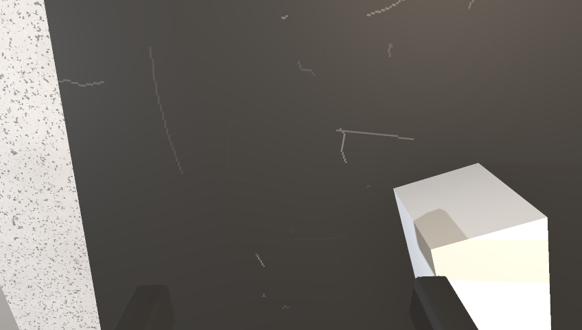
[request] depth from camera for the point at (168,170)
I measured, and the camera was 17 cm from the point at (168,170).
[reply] 17 cm
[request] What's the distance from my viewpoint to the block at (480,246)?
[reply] 13.2 cm
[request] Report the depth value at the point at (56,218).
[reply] 18.1 cm
